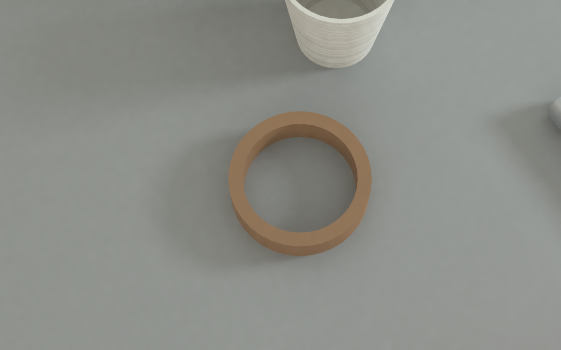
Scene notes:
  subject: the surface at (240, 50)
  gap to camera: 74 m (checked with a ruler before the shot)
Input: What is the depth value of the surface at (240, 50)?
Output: Roughly 73.5 centimetres. The 74 m figure must have the wrong number or unit.
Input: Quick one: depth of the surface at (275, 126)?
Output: 68.9 centimetres
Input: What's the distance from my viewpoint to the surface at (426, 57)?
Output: 73.1 centimetres
